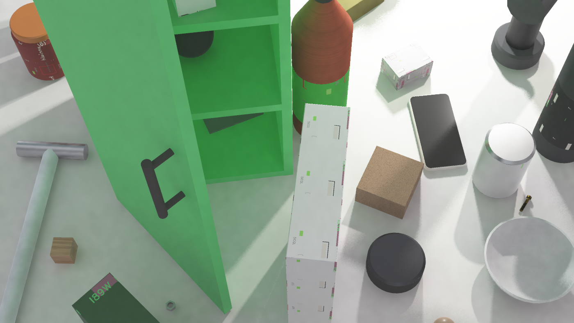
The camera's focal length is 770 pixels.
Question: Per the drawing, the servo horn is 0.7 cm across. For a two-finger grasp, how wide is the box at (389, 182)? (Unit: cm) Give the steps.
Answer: Depth ≈ 117.9 cm
Edge pixels: (364, 172), (414, 191)
Span in pixels = √((414 - 364)² + (191 - 172)²) = 53 px
Actual span = depth · span in pixels / focal length = 117.9 · 53 / 770 = 8.1 cm
